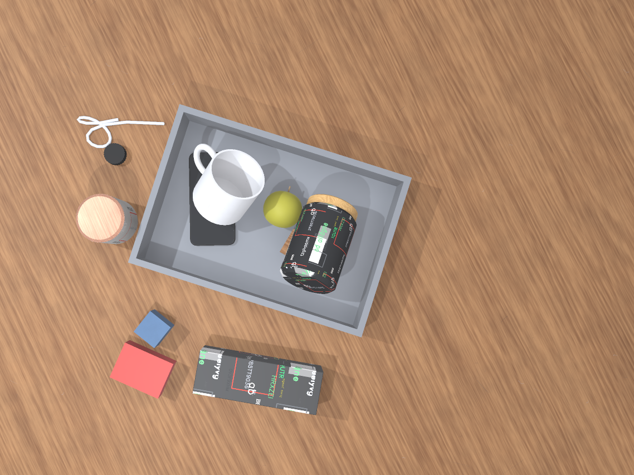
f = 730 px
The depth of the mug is 1.187 m.
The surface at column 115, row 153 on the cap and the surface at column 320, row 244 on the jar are 0.378 m apart.
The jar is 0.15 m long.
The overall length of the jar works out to 0.15 m.
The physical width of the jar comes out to 0.087 m.
